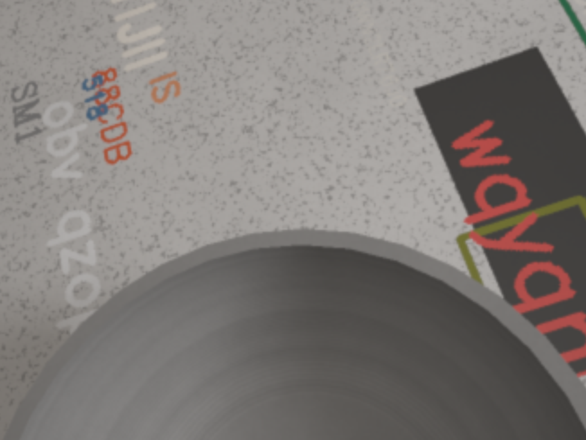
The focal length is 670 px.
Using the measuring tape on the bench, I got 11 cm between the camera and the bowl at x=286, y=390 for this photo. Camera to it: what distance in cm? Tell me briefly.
11 cm.
